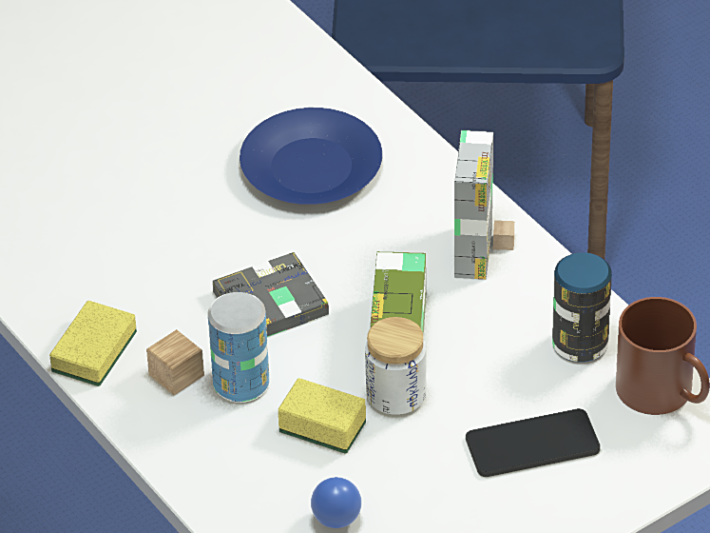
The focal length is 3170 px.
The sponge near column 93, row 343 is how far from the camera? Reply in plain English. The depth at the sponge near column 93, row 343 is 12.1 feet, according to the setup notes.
Using the given value, 12.1 feet.
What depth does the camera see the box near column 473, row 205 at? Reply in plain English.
Depth: 12.2 feet.
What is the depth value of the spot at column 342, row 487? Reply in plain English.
The camera is 11.4 feet from the spot at column 342, row 487.
